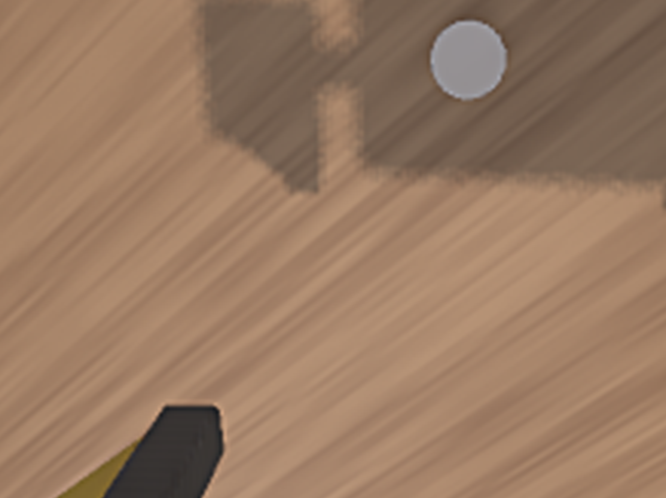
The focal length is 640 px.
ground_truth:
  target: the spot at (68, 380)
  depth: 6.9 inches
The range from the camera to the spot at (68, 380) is 6.9 inches.
